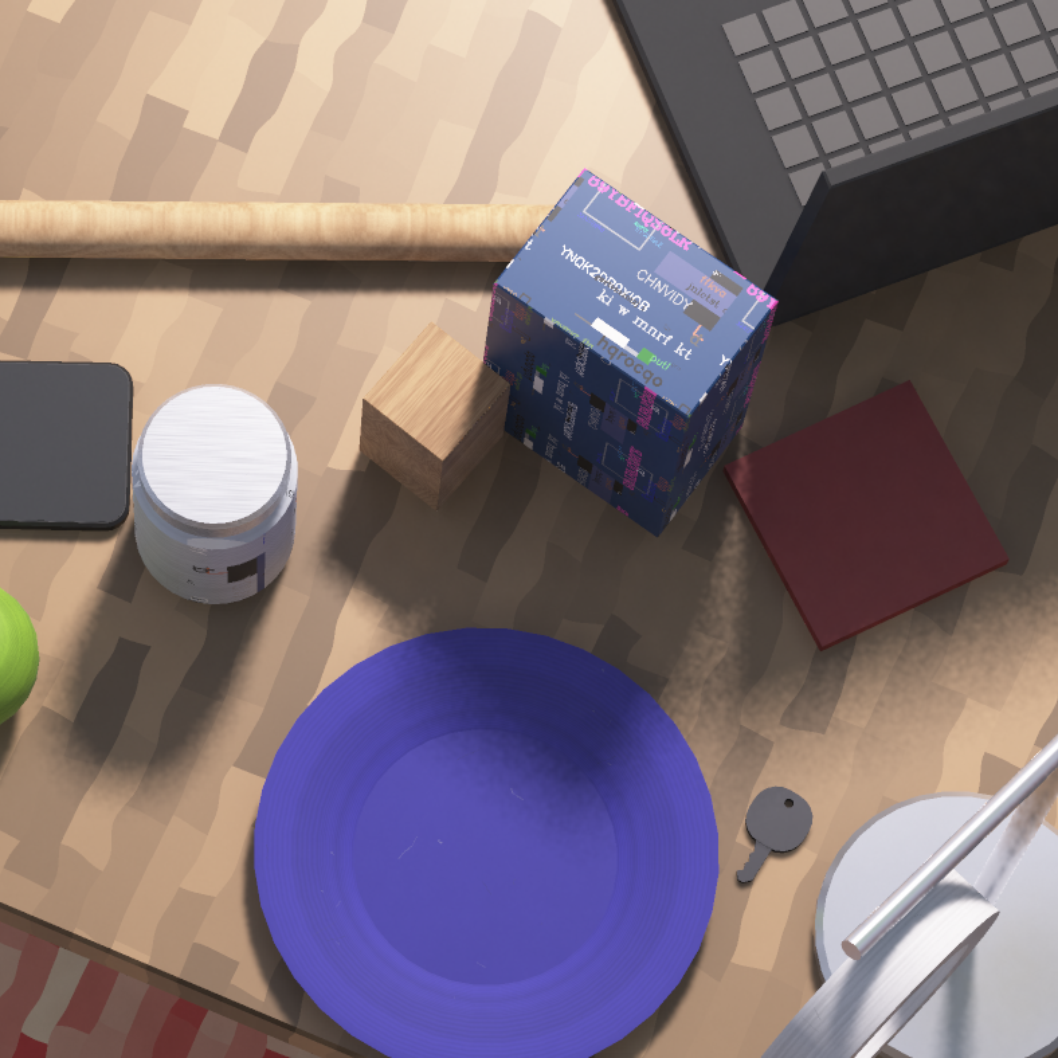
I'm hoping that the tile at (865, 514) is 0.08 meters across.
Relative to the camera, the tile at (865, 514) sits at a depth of 2.21 meters.
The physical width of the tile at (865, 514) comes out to 0.09 meters.
